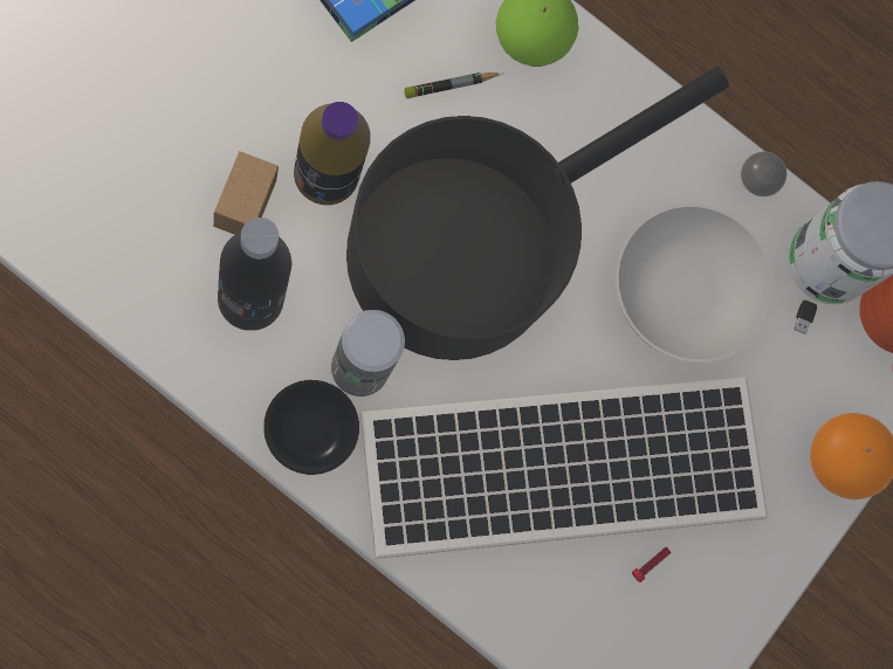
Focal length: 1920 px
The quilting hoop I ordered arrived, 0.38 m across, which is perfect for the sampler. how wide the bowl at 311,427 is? 0.08 m
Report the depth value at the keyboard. 1.72 m
